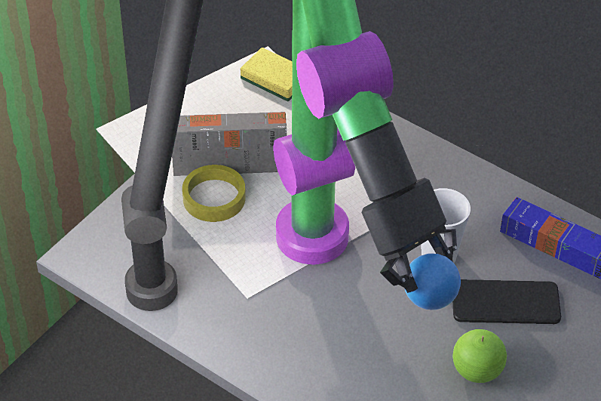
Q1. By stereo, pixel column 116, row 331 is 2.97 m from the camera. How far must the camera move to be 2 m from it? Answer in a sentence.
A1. Going by the figure you gave, it's 0.97 m.

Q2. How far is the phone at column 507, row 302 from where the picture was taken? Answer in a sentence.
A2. The depth is 2.1 m.

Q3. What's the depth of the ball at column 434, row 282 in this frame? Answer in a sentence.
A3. It's 1.73 m away.

